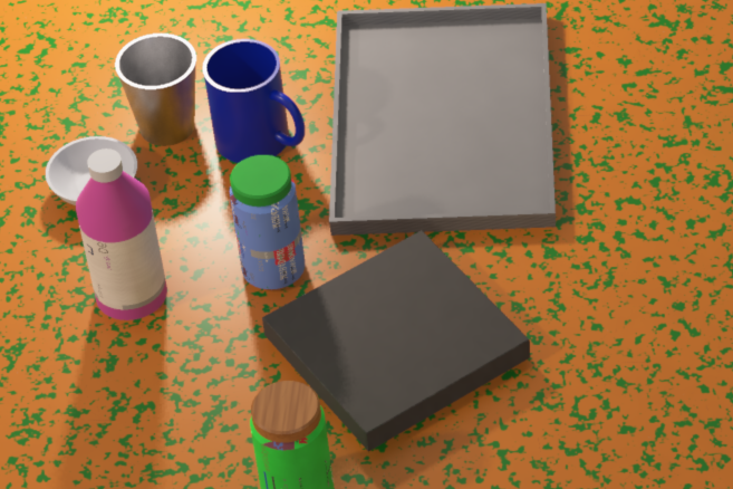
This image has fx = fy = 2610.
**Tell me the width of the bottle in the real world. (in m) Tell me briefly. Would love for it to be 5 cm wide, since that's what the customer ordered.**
It's about 0.07 m across.

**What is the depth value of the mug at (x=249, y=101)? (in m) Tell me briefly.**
The depth is 2.53 m.

